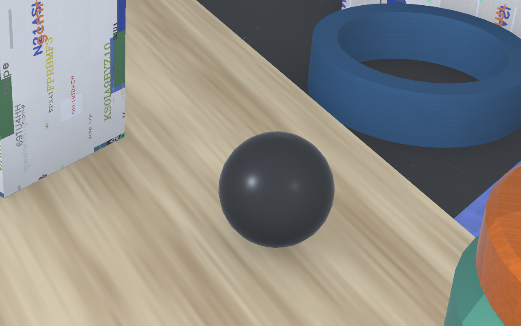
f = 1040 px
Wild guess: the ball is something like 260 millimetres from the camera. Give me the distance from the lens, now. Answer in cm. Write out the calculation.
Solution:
Actual span ≈ 3.6 cm
Edges: (220, 201), (333, 177)
Span in the image = √((333 - 220)² + (201 - 177)²) = 116 px
Distance = focal length × actual span / span in the image = 1040 × 3.6 / 116 = 32.3 cm
